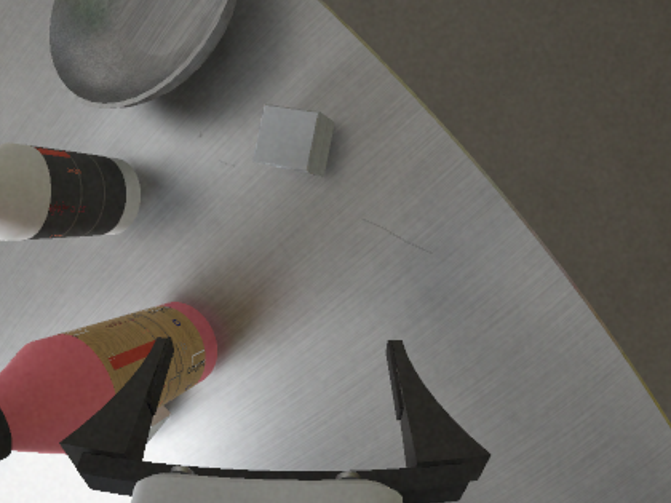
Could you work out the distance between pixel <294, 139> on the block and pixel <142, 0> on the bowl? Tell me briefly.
About 16.7 cm.

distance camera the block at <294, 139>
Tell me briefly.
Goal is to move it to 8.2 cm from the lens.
Roughly 22.5 cm.

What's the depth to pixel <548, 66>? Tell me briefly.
About 103.6 cm.

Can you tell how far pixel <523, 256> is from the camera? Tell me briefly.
Somewhere near 23.1 cm.

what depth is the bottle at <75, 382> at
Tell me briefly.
Maybe 16.9 cm.

